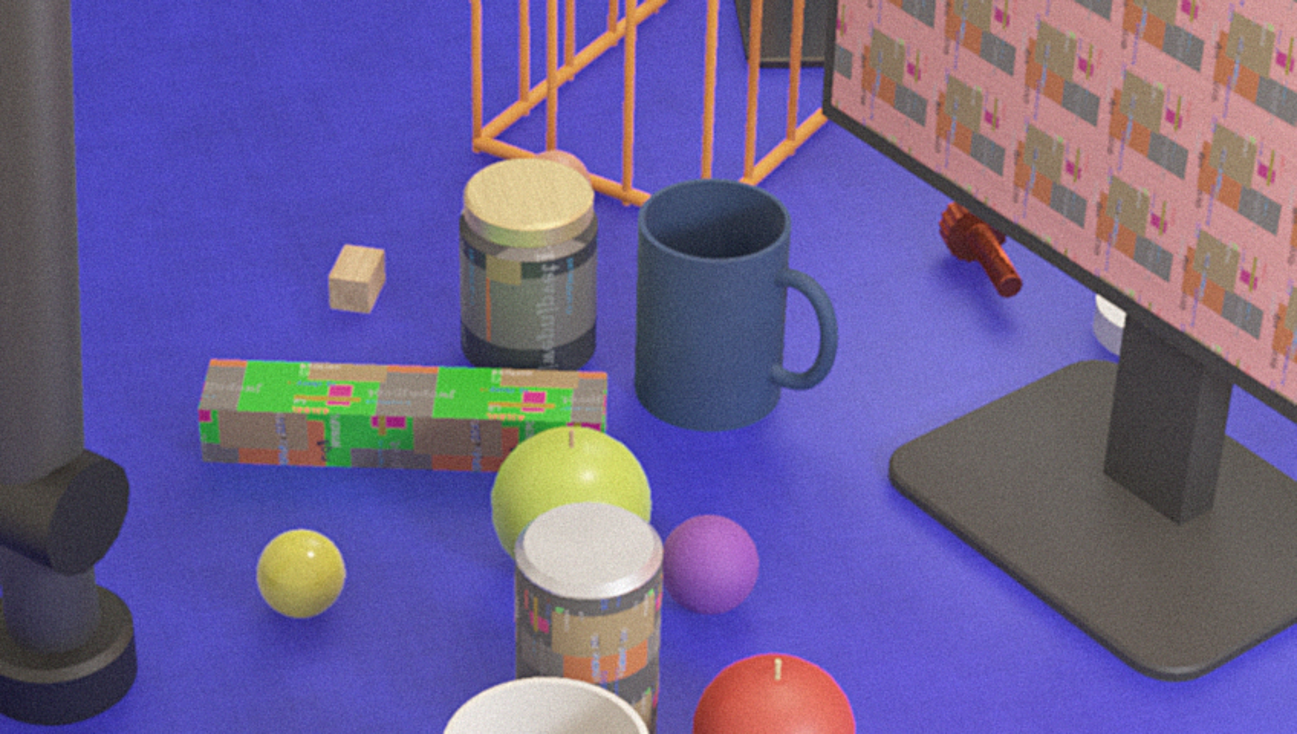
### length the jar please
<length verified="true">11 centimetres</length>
11 centimetres

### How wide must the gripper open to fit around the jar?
7 centimetres

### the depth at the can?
131 centimetres

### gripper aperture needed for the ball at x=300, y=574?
4 centimetres

